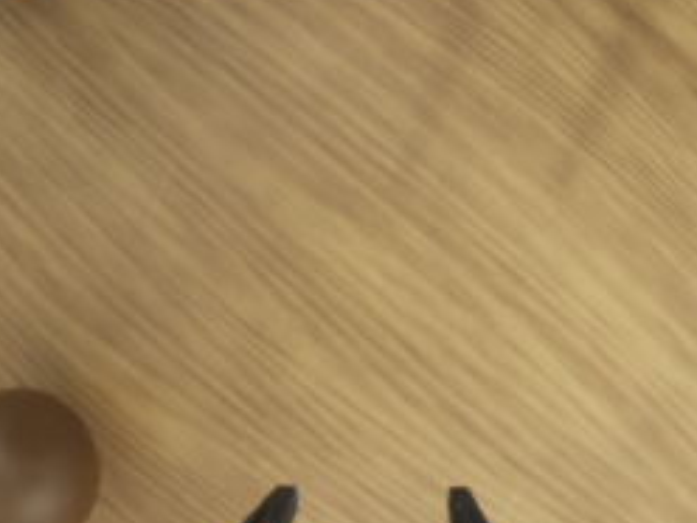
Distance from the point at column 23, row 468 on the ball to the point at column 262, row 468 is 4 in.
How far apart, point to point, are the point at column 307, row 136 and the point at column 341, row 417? 4.5 in.
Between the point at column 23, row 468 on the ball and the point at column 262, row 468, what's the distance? 4 in.
